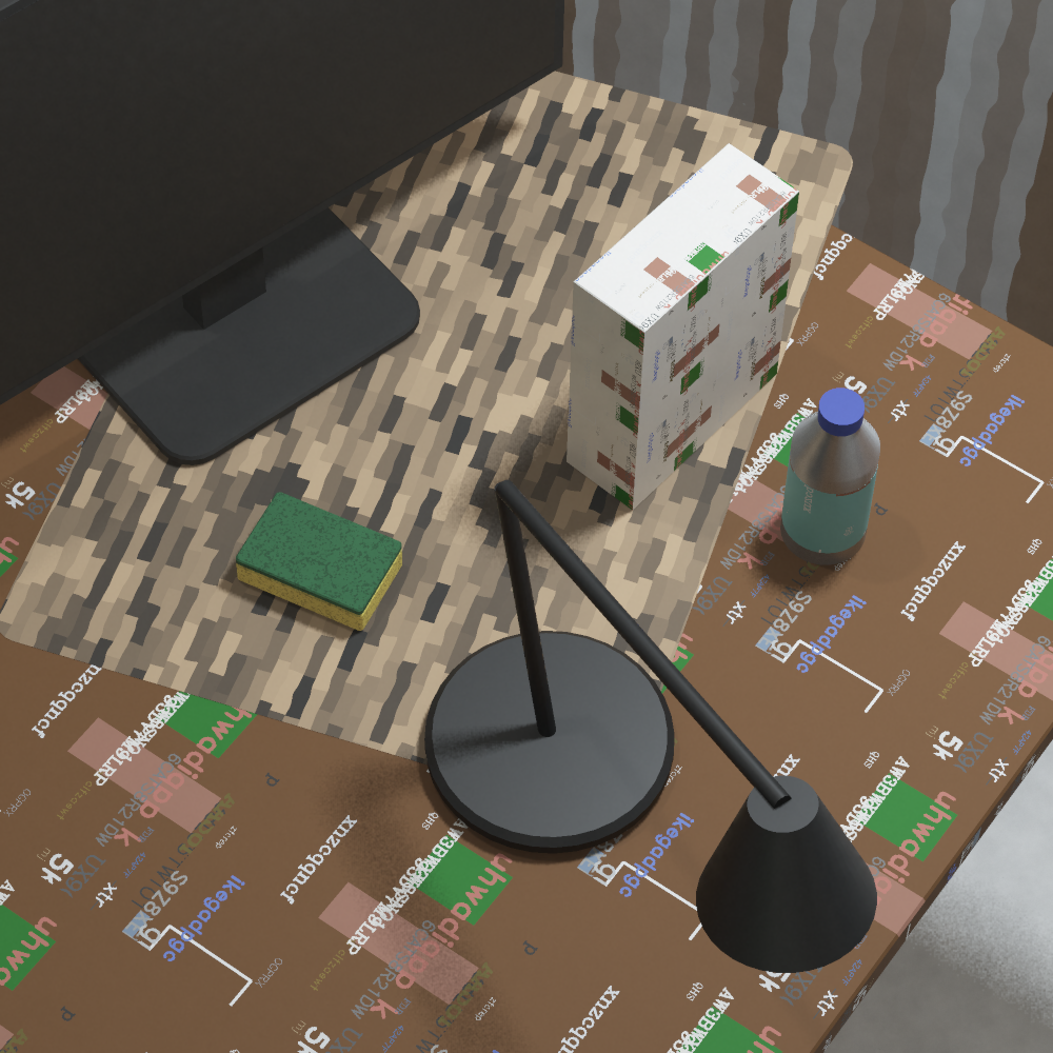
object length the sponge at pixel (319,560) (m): 0.1
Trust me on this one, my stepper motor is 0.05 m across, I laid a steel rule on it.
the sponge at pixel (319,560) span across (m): 0.07
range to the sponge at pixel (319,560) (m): 2.32
